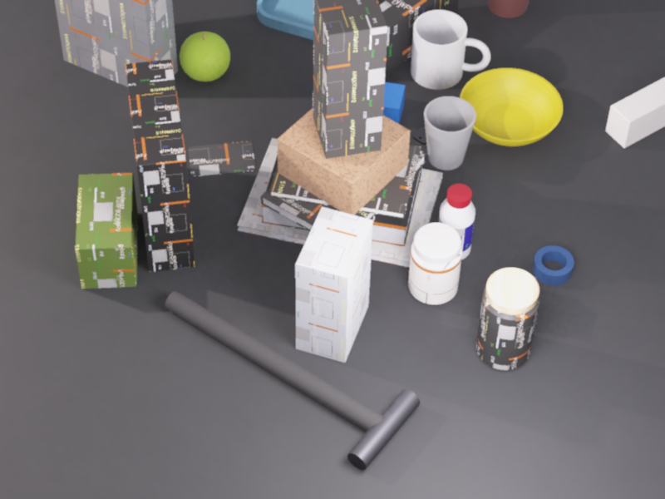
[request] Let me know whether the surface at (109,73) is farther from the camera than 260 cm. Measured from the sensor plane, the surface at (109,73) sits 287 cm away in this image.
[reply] Yes.
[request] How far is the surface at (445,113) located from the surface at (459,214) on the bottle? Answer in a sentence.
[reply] It comes to 26 cm.
